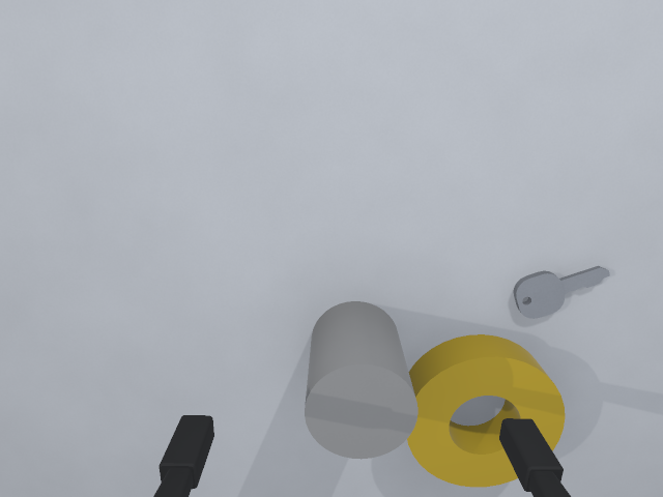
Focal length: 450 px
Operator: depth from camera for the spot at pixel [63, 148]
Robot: 18.1 cm
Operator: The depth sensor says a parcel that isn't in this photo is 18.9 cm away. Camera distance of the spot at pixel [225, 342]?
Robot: 20.9 cm
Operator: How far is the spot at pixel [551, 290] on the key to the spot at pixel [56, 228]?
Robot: 21.6 cm
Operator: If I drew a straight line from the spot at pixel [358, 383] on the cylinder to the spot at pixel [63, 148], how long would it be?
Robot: 14.9 cm
